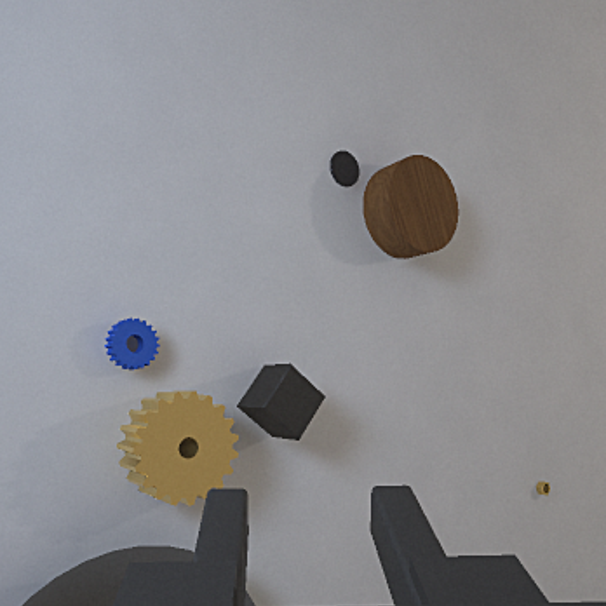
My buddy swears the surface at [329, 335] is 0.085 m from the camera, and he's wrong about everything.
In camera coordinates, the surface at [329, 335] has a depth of 0.349 m.
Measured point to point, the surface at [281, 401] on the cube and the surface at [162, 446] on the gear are 0.063 m apart.
